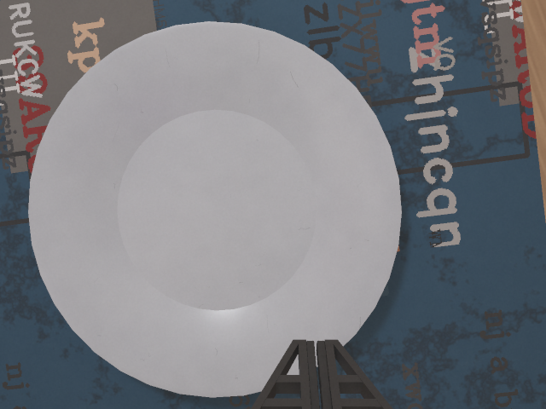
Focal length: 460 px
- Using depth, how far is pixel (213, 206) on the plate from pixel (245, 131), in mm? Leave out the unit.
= 42
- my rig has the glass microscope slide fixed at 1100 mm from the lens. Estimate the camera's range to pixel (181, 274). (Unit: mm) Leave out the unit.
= 242
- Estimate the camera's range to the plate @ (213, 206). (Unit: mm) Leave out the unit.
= 239
